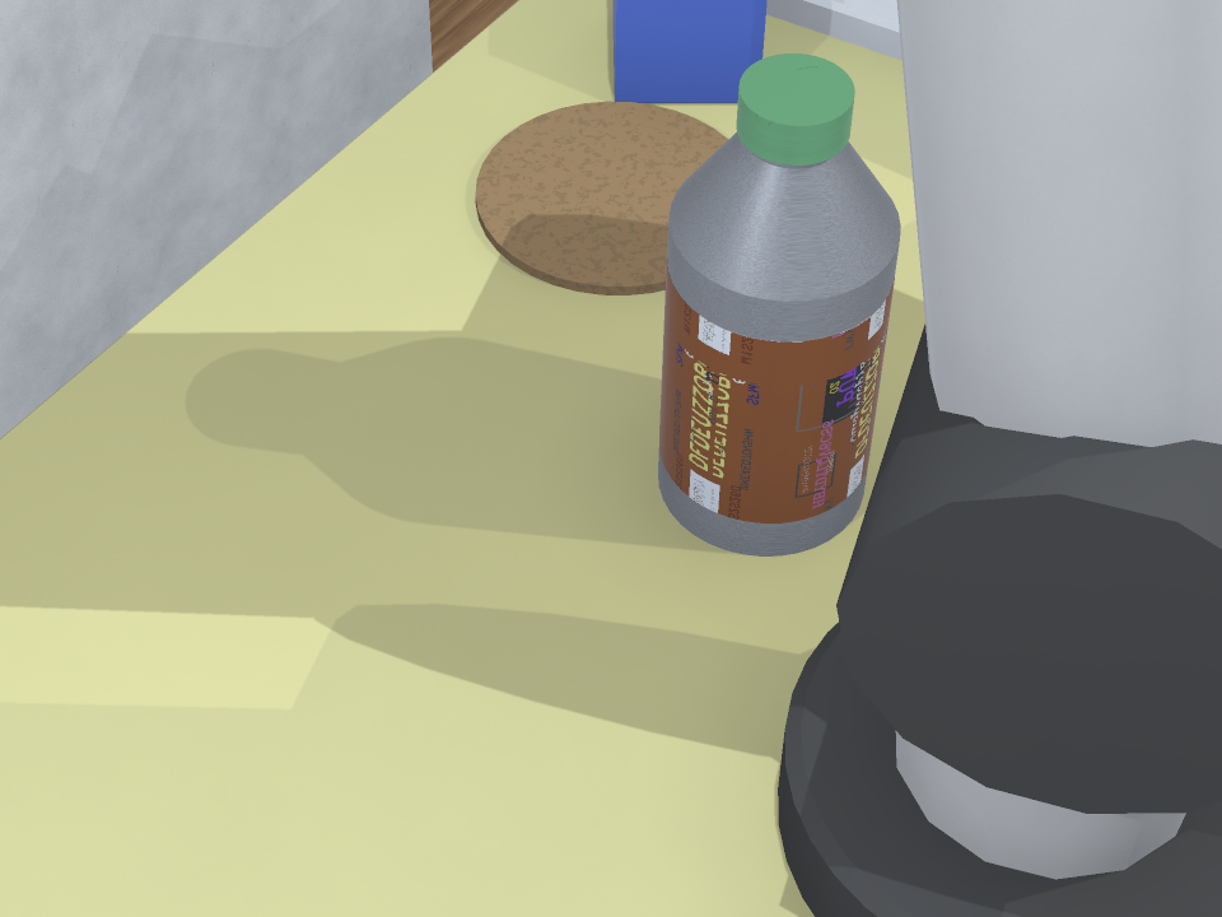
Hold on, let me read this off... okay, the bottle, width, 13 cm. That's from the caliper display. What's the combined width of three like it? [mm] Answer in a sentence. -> That comes to 390 mm.
